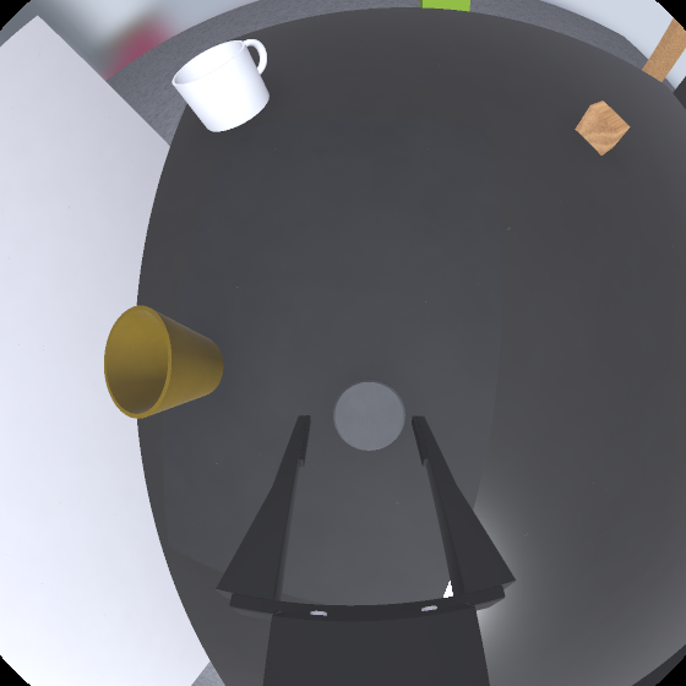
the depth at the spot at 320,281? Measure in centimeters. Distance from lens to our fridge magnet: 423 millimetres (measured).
21.8 centimeters

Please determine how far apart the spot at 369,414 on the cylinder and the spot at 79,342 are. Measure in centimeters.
53 centimeters

